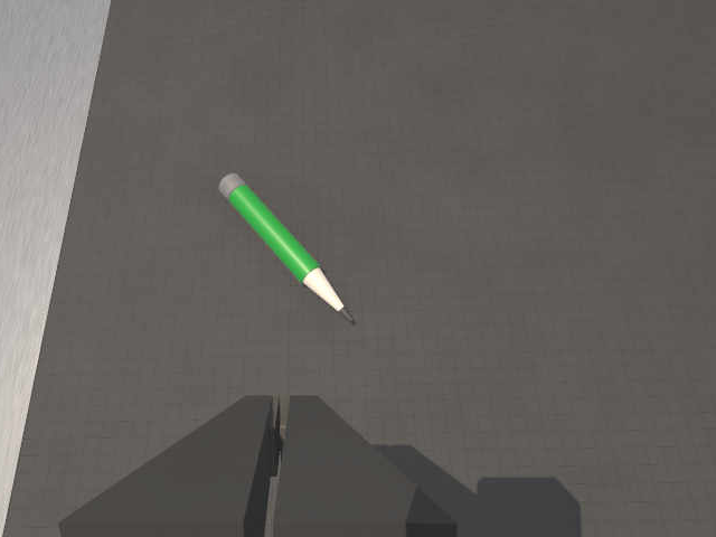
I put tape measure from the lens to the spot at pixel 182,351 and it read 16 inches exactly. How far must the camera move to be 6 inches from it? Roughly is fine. That comes to 10 inches.
